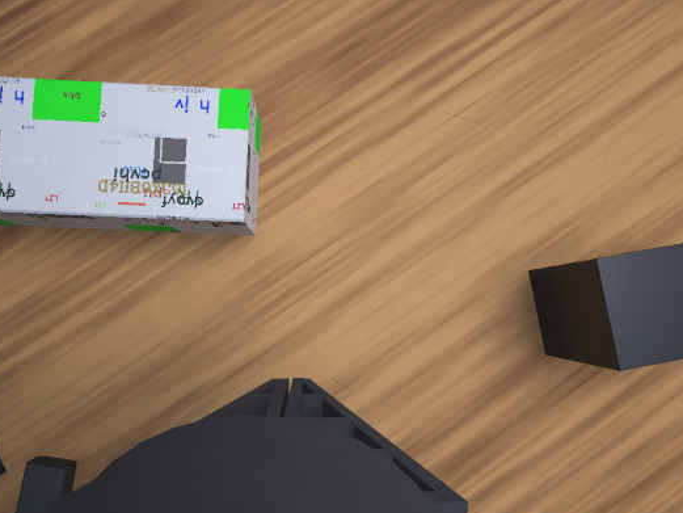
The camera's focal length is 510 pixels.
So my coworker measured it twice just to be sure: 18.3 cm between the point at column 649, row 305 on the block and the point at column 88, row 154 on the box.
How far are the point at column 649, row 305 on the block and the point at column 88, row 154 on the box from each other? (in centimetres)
18.3

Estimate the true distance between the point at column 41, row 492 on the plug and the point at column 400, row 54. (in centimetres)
21.4

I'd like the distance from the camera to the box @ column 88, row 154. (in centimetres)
16.7

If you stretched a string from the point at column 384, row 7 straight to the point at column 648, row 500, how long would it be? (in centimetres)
22.3

